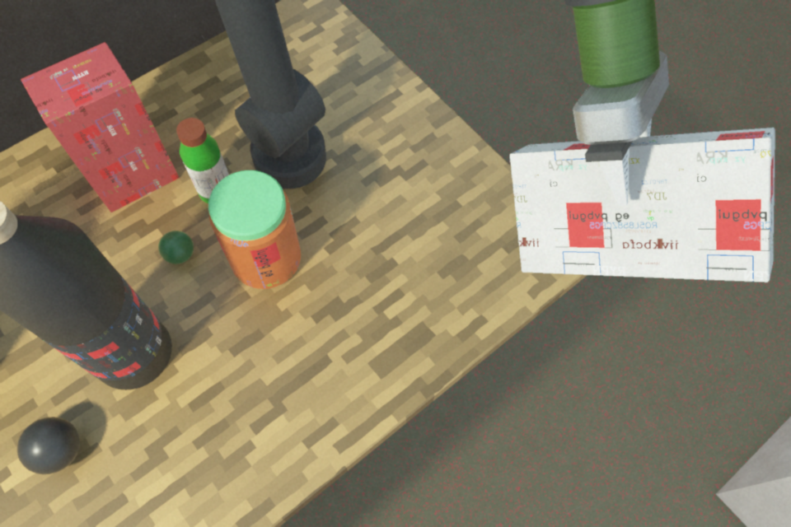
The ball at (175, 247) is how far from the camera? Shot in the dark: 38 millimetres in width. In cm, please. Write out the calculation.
True span ≈ 3.8 cm
Endpoints: (158, 247), (193, 247)
Span in pixels = 193 - 158 = 35 px
Focal length ≈ 660 px
Depth = focal length * true span / span in pixels = 660 * 3.8 / 35 = 71.7 cm
